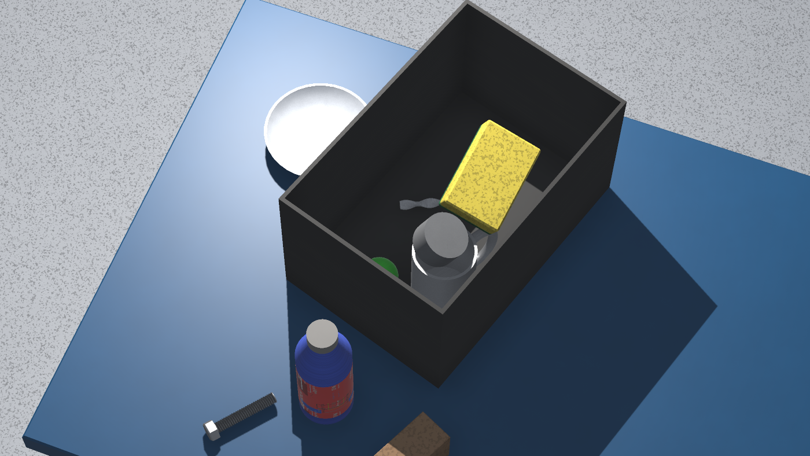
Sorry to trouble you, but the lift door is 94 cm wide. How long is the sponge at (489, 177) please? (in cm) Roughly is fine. 10 cm
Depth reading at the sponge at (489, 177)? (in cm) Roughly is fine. 194 cm
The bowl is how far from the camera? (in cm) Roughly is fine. 212 cm
